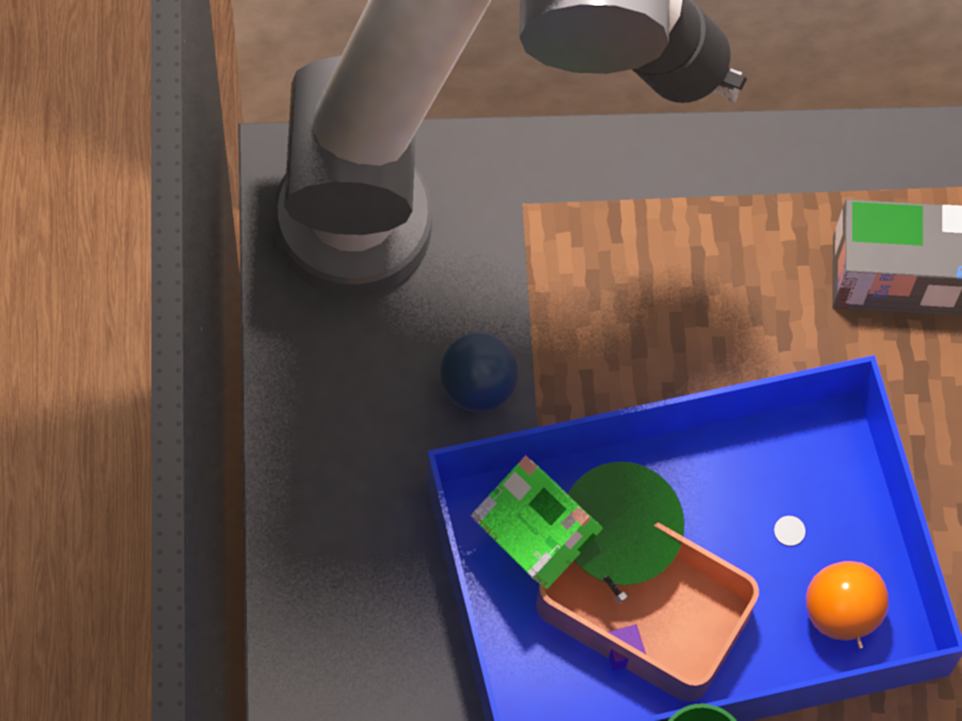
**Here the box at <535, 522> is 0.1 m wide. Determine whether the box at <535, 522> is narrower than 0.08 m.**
no

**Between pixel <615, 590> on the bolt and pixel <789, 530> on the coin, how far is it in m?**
~0.19 m

